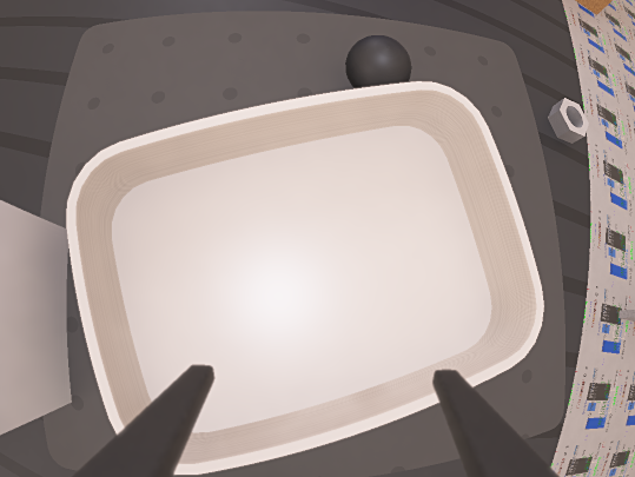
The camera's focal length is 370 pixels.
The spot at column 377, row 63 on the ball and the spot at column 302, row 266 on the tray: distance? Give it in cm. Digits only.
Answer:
12.7
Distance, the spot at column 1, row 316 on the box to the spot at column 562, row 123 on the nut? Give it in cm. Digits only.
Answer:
38.9
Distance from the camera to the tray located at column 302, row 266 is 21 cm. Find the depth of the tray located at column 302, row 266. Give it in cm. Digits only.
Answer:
21
